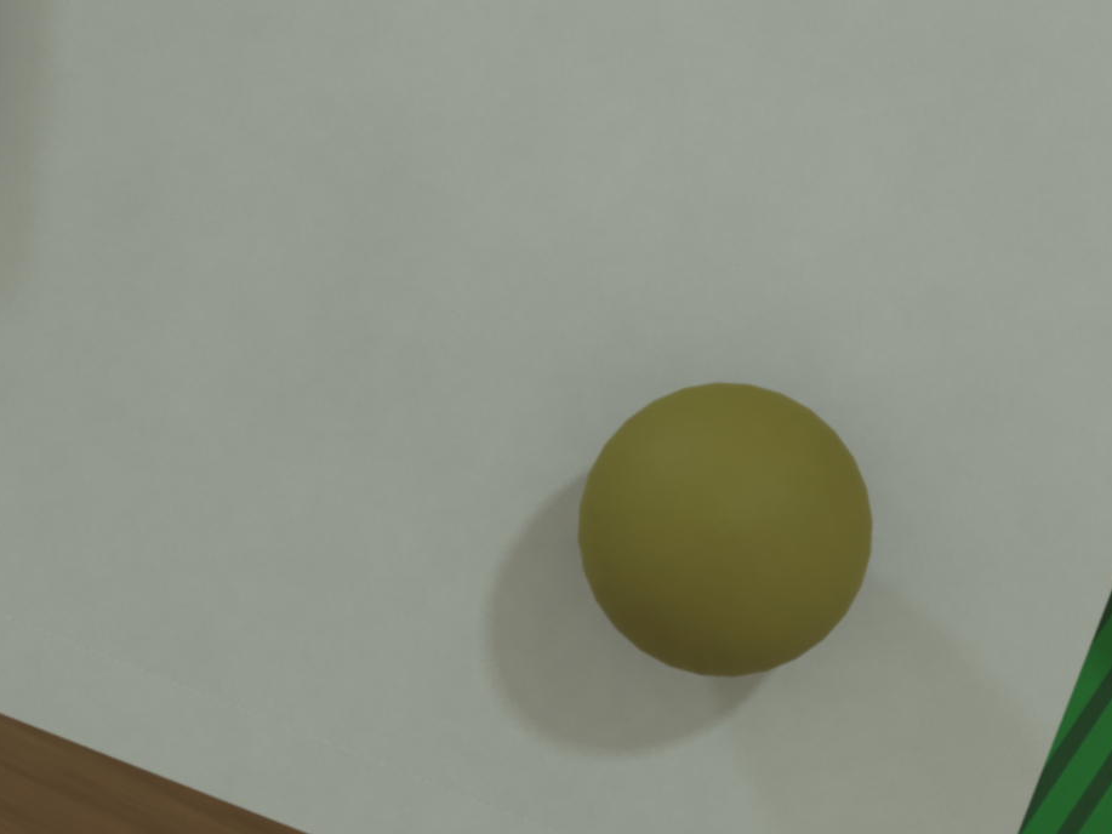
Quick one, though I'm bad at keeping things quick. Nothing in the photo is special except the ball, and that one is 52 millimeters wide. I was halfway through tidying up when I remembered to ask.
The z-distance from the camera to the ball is 422 millimeters.
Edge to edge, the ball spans 52 millimeters.
